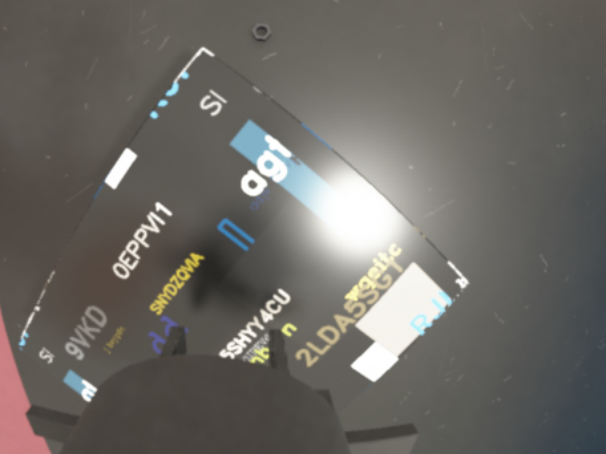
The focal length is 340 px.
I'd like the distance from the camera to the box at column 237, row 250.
15.8 cm
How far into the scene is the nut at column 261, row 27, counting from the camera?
17.5 cm
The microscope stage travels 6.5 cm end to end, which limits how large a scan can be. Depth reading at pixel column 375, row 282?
17.1 cm
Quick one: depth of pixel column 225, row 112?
14.4 cm
